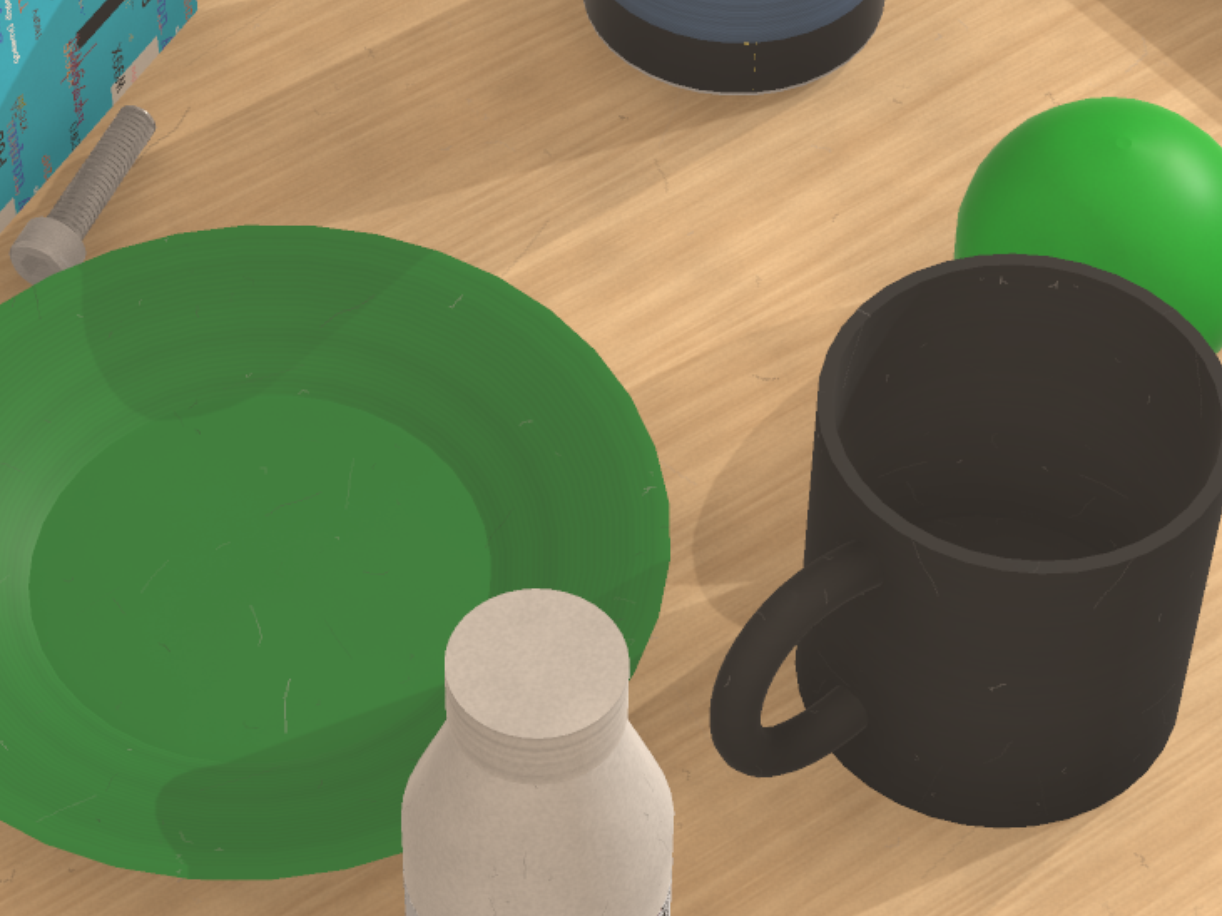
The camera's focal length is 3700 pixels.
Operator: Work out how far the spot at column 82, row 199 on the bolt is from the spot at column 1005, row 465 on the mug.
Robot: About 8.7 inches
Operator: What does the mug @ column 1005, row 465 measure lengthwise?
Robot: About 4.5 inches
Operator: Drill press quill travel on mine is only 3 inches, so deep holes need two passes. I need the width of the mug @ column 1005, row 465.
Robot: About 3.1 inches
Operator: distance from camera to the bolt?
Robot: About 33.6 inches
